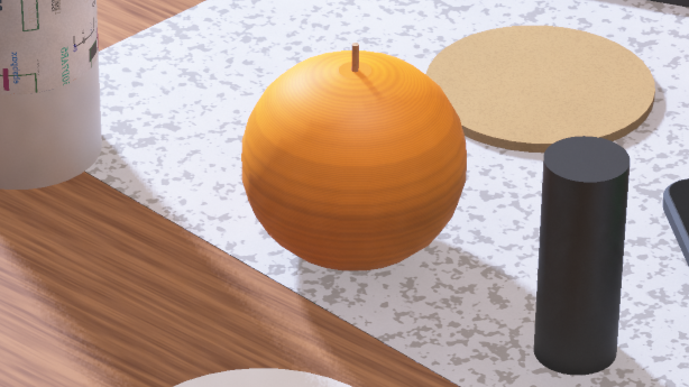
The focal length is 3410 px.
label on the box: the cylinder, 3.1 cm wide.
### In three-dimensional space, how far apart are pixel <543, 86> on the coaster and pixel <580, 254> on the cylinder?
~20.8 cm

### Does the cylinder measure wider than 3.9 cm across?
nope

